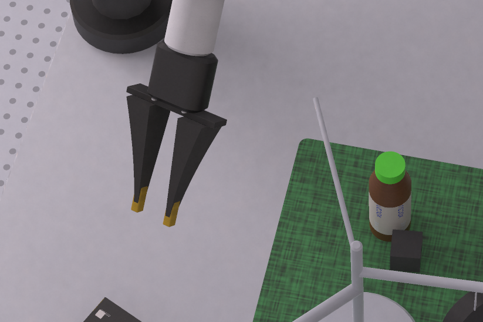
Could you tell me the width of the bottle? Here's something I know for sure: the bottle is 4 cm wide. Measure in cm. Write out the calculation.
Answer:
Physical span = 4.0 cm (given)
No estimate is needed, so the answer is 4.0 cm.
